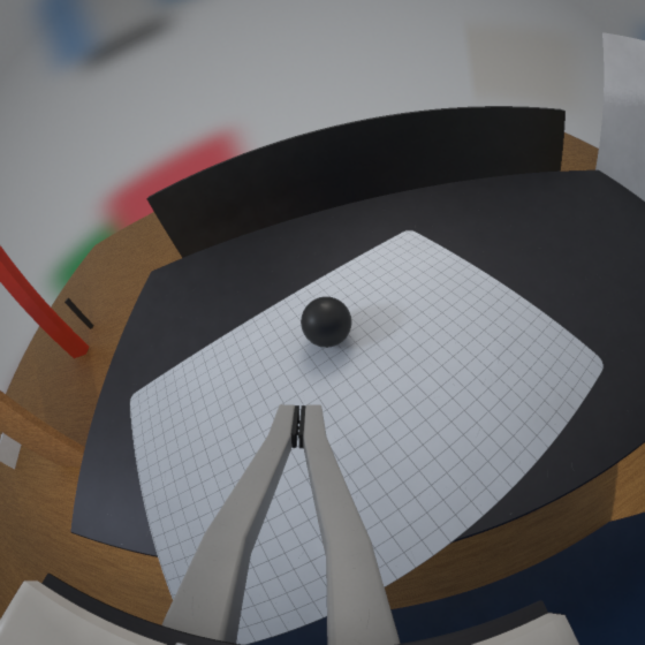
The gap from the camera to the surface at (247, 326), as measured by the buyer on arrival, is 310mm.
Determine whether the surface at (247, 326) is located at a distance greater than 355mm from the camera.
no
